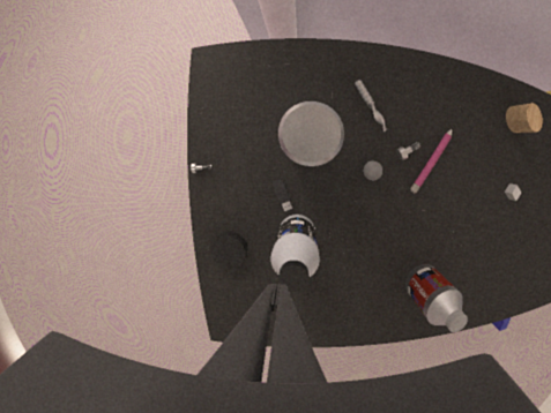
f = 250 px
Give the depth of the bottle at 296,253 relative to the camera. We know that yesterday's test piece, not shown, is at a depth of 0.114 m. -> ~0.256 m
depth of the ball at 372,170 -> ~0.326 m
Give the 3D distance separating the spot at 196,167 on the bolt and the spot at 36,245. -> ~2.432 m
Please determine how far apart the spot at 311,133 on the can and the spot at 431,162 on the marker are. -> ~0.224 m
